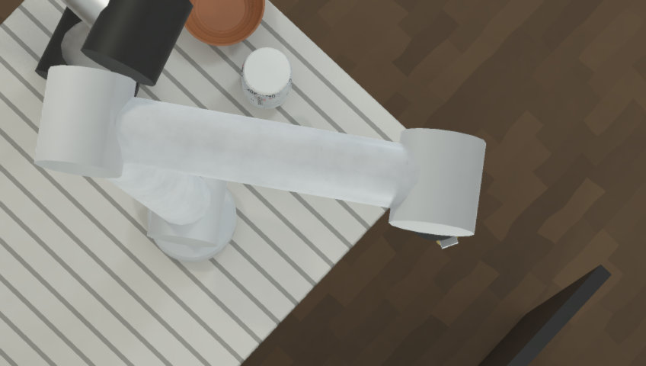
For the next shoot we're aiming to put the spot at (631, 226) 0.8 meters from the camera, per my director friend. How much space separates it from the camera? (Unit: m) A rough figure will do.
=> The depth is 3.7 meters.
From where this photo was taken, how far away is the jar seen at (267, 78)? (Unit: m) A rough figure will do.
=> It's roughly 3 meters from the lens.
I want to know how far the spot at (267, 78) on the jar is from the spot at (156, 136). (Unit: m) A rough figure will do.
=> Just about 0.7 meters.
